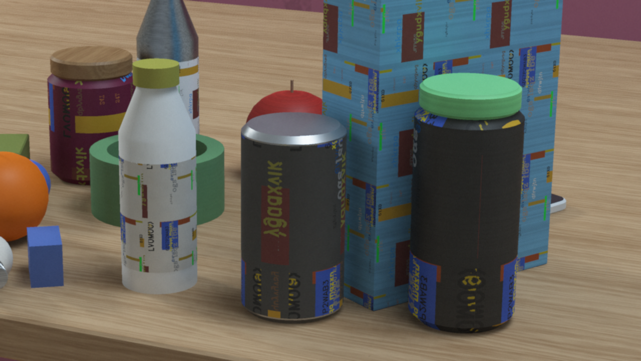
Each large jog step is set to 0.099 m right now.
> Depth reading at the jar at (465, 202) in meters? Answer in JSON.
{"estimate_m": 0.923}
